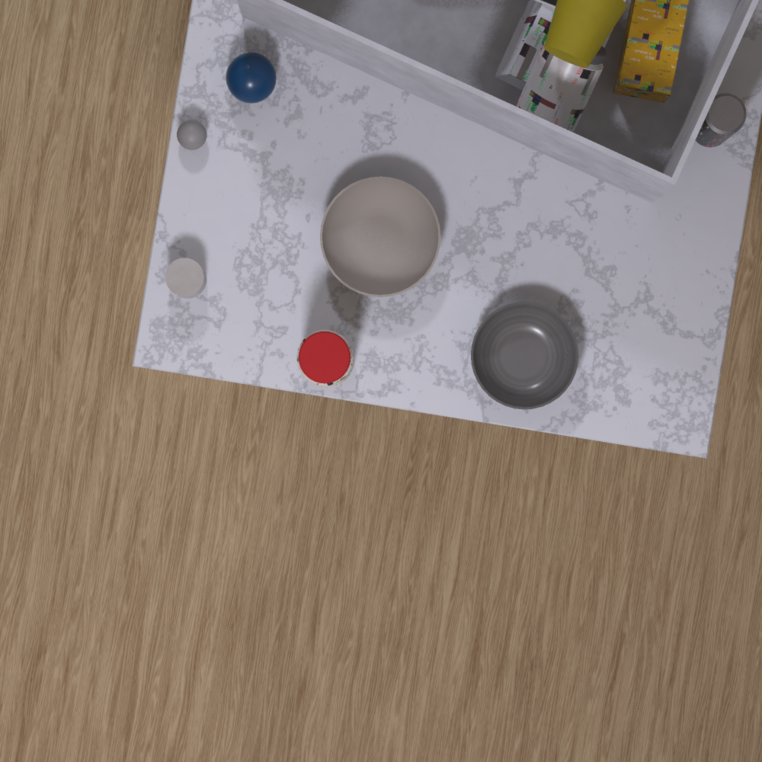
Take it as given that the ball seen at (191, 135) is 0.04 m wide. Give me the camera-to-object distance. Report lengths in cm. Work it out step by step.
True span ≈ 4.0 cm (given)
Edge pixels: (177, 134), (206, 134)
Span in pixels = 206 − 177 = 29 px
Focal length ≈ 2130 px
Distance from the camera = focal length × true span ÷ span in pixels = 2130 × 4.0 ÷ 29 = 293.8 cm
